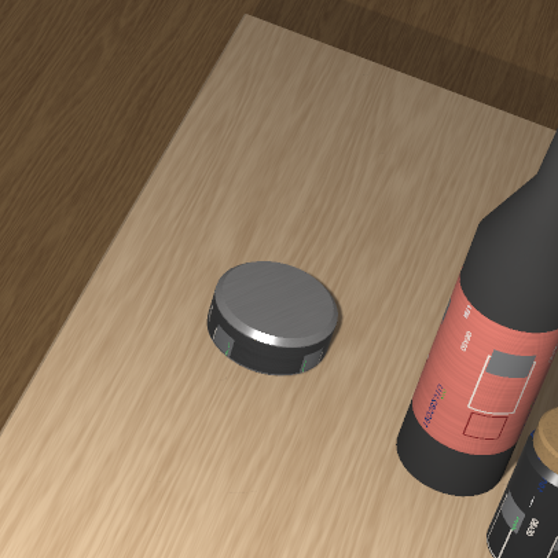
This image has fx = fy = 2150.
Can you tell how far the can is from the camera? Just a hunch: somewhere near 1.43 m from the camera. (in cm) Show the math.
True size ~ 8.3 cm
Edges: (212, 298), (330, 337)
Size in pixels = sqrt((330 - 212)**2 + (337 - 298)**2) = 124 px
Distance from the camera = focal length * true size / size in pixels = 2150 * 8.3 / 124 = 143.9 cm
